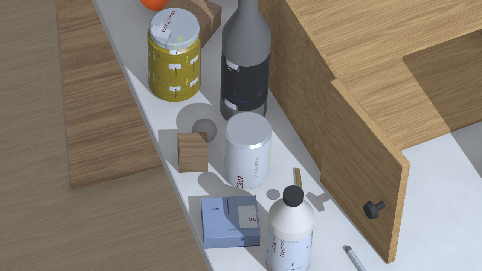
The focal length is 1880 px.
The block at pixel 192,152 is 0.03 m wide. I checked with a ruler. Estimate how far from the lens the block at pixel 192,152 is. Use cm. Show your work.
True span ≈ 3.0 cm, as given
Edge pixels: (177, 153), (207, 151)
Span in pixels = √((207 - 177)² + (153 - 151)²) = 30 px
Distance from the camera = focal length · true span / span in pixels = 1880 · 3.0 / 30 = 188.0 cm
